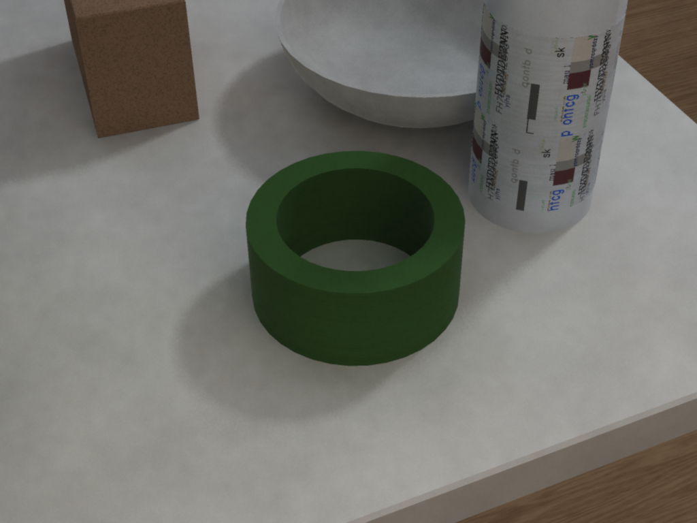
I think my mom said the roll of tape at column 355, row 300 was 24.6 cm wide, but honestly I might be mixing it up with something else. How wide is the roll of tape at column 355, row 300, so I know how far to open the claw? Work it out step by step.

Depth ~ 53.2 cm
Edges: (249, 261), (462, 254)
Apparent size = sqrt((462 - 249)**2 + (261 - 254)**2) = 213 px
Focal length ~ 1130 px
Actual size = depth * apparent size / focal length = 53.2 * 213 / 1130 = 10.0 cm
